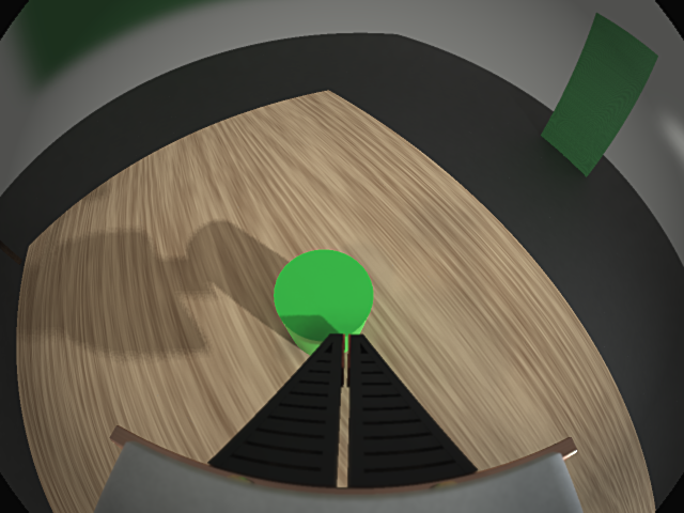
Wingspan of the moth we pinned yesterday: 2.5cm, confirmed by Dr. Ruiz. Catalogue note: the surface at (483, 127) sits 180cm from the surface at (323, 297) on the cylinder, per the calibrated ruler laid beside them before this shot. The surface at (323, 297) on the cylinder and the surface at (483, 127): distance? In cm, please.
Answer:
180cm
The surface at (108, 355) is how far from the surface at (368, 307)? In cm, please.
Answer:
16.4cm
